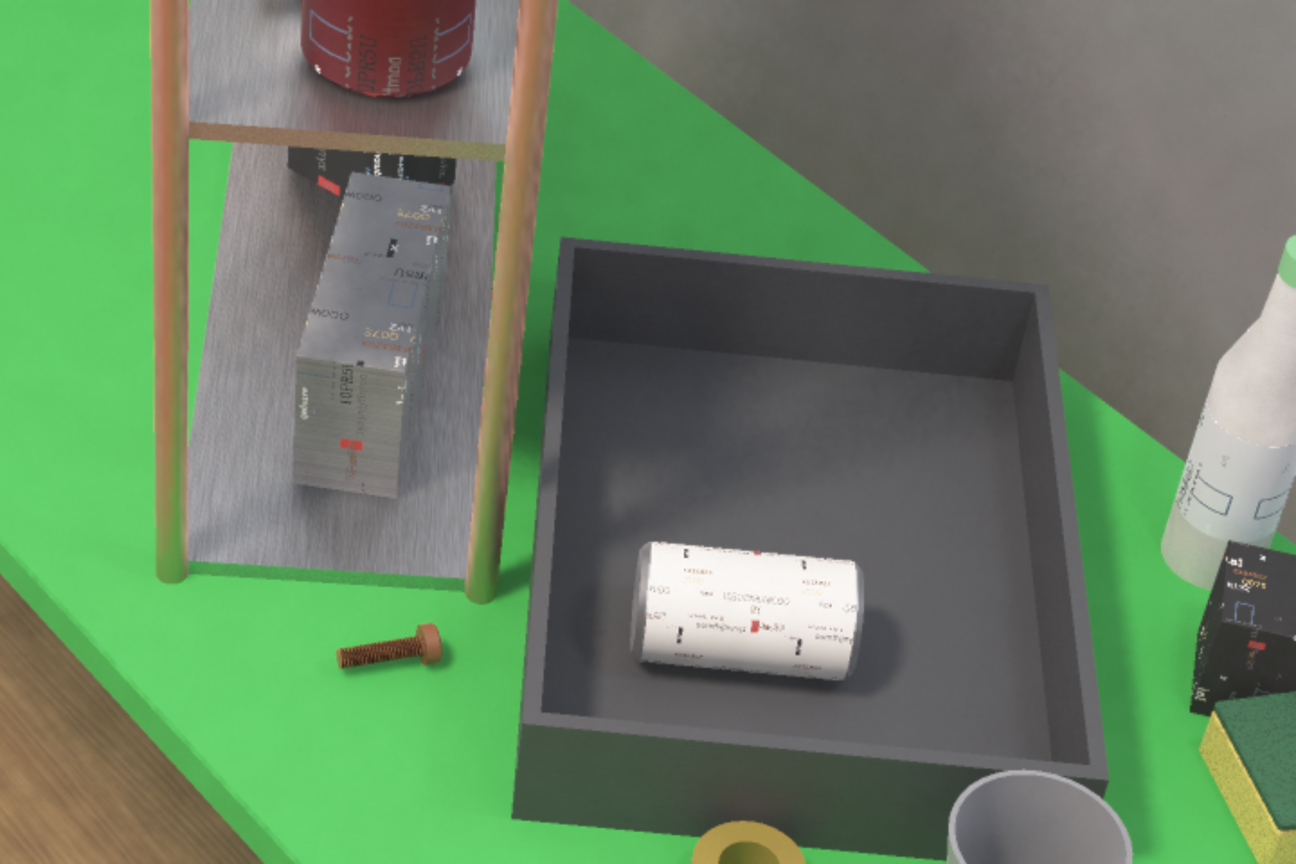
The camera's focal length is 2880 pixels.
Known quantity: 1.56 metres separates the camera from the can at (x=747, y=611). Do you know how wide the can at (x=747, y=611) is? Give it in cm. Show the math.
Distance ~ 156.0 cm (as stated)
Endpoints: (742, 671), (753, 551)
Span in pixels = sqrt((753 - 742)**2 + (671 - 551)**2) = 121 px
Real span = distance * span in pixels / focal length = 156.0 * 121 / 2880 = 6.6 cm
